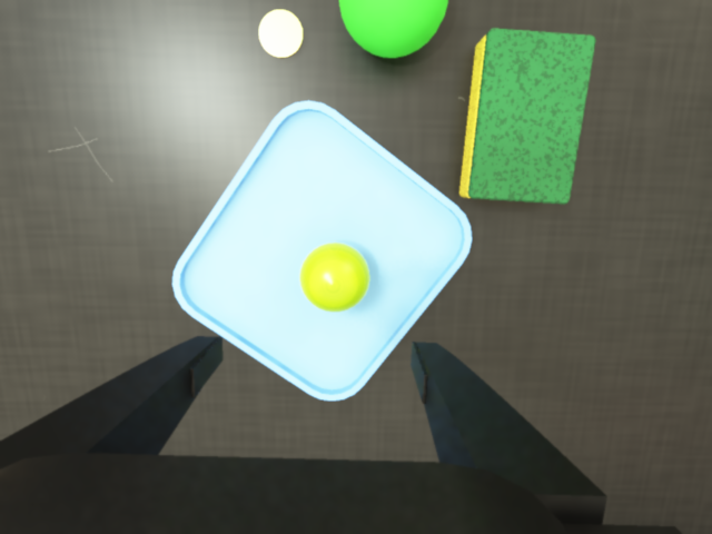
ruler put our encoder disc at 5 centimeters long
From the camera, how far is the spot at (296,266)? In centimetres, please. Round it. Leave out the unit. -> 26
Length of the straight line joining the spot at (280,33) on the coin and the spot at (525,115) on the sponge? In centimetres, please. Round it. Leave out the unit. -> 15
